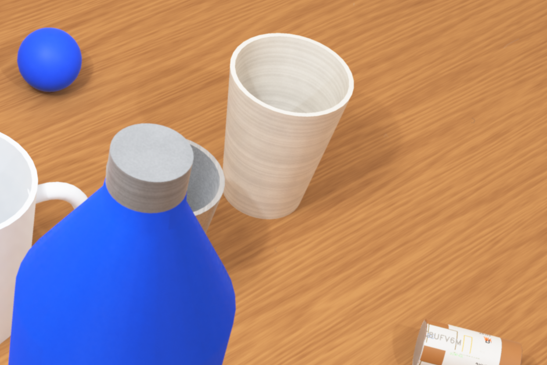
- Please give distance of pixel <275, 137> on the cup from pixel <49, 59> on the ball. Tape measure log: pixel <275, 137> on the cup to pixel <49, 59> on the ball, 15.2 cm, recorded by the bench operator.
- 15.2 cm
